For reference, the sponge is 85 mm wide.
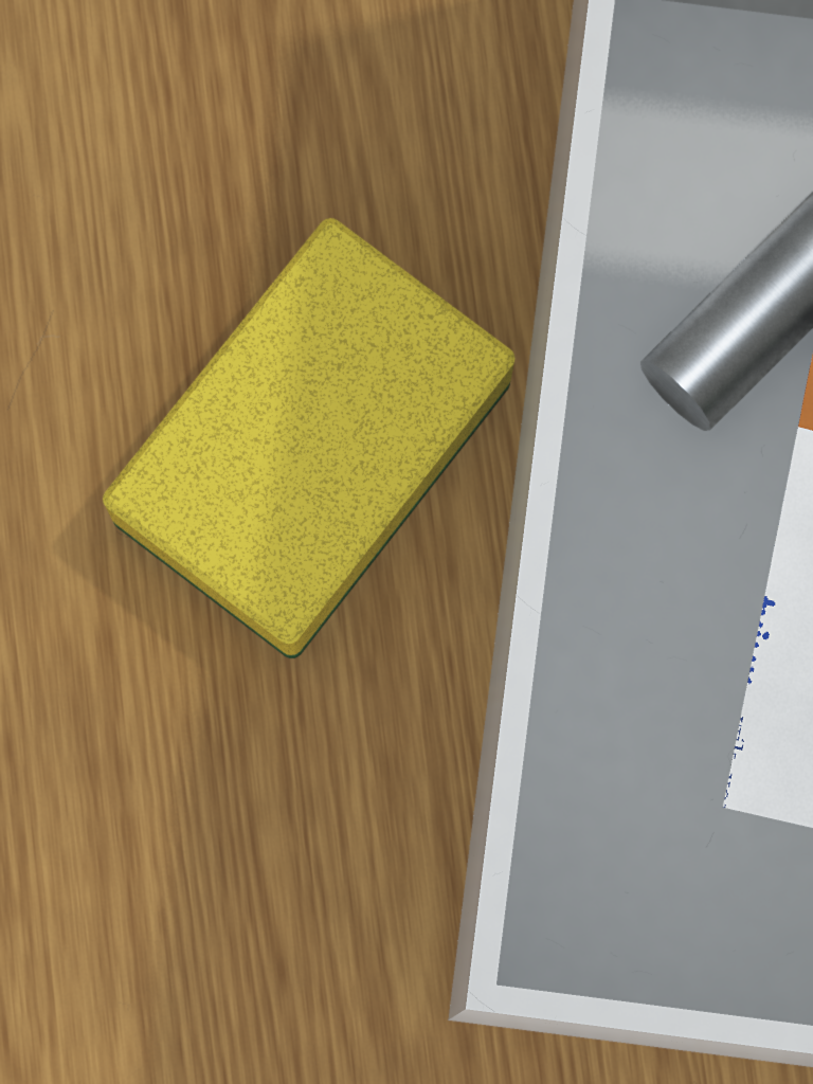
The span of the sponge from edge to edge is 85 mm.
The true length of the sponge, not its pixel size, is 127 mm.
